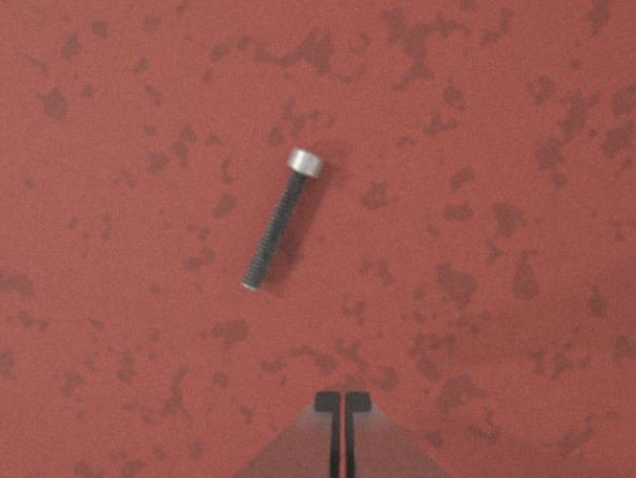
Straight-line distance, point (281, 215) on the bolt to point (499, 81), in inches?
~2.8 inches

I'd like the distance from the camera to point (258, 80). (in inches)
~6.3 inches

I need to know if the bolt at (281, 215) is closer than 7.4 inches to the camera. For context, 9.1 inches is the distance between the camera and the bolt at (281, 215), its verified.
no

